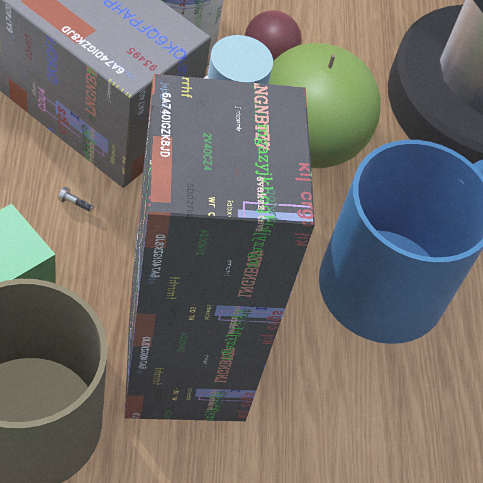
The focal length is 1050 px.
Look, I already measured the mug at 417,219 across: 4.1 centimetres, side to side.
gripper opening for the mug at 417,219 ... 4.1 centimetres
